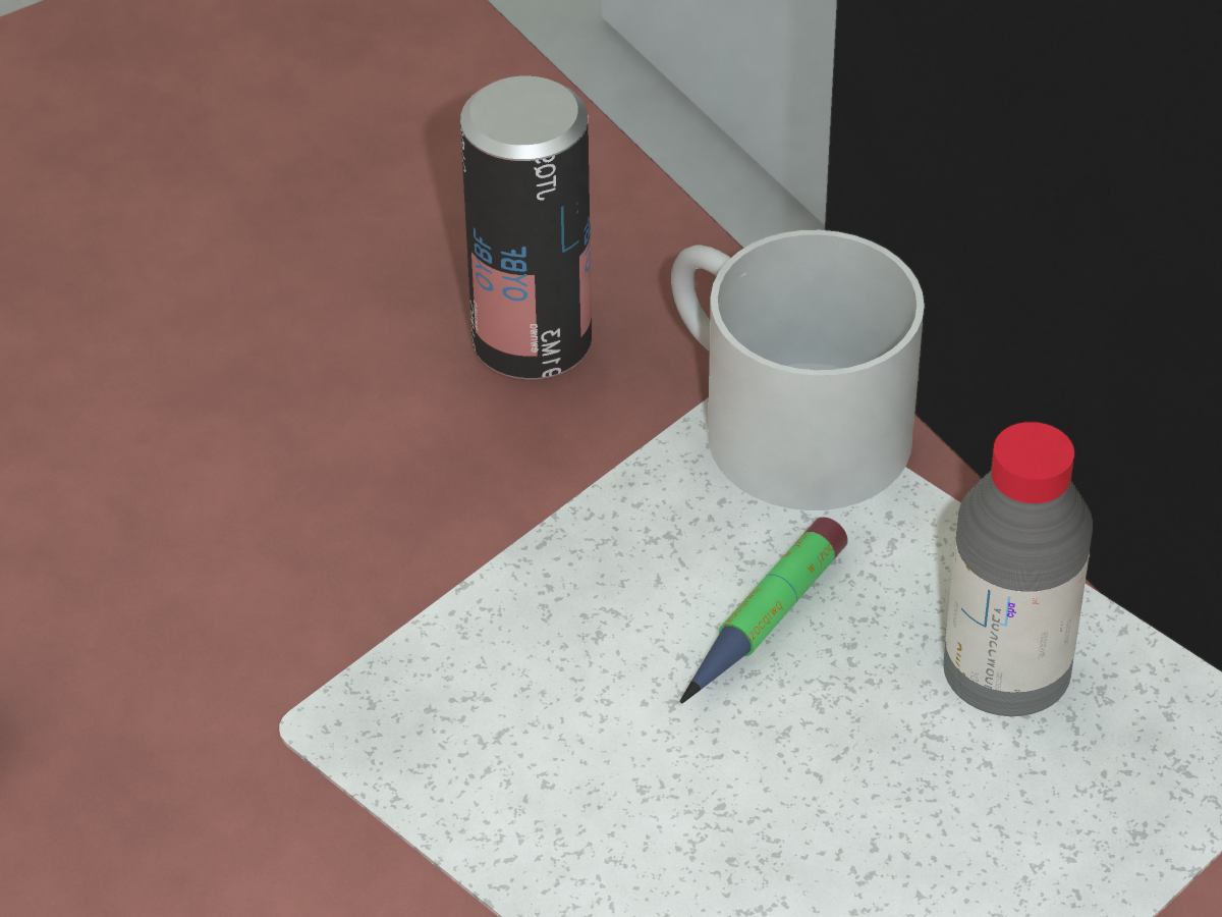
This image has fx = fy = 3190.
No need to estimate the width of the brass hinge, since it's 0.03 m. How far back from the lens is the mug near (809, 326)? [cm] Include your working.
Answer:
Real size ≈ 8.9 cm
Opposite edges: (708, 385), (919, 354)
Size in the image = √((919 − 708)² + (385 − 354)²) = 213 px
Depth = focal length × real size ÷ size in the image = 3190 × 8.9 ÷ 213 = 133.3 cm
